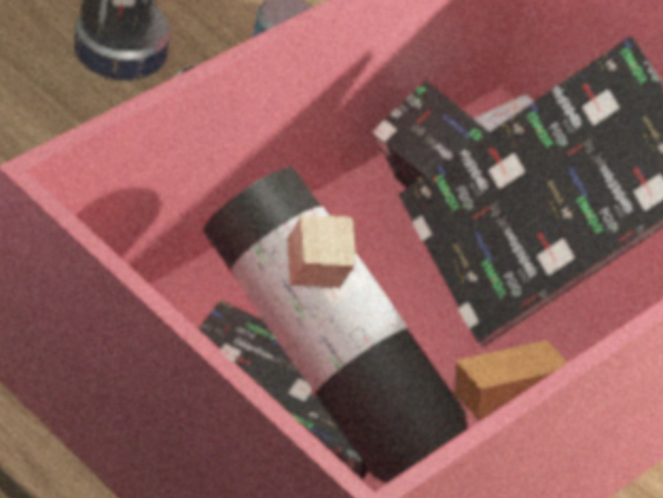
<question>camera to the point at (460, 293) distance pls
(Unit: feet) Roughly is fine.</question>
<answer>Approximately 7 feet.</answer>
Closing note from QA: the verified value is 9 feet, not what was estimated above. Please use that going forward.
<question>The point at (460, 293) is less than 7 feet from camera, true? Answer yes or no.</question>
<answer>No.</answer>
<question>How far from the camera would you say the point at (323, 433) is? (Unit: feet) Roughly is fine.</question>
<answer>Approximately 9 feet.</answer>
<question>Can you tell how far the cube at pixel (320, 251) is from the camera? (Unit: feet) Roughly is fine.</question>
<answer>Approximately 8 feet.</answer>
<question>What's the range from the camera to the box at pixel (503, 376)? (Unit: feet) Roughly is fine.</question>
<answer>Approximately 8 feet.</answer>
